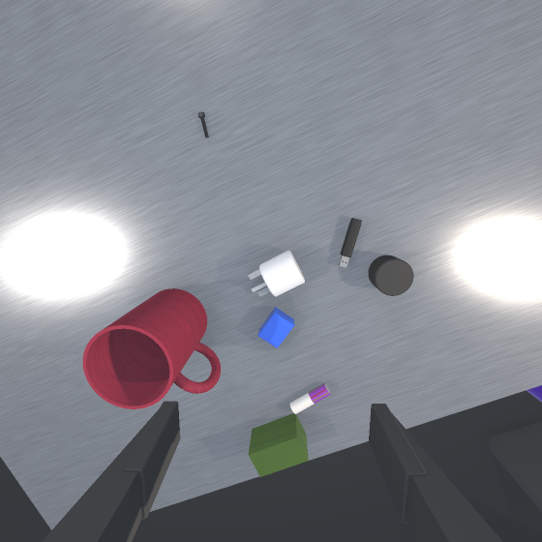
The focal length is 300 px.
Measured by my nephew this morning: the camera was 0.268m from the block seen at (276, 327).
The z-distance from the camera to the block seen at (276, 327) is 0.268m.
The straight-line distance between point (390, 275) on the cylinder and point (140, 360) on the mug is 0.221m.
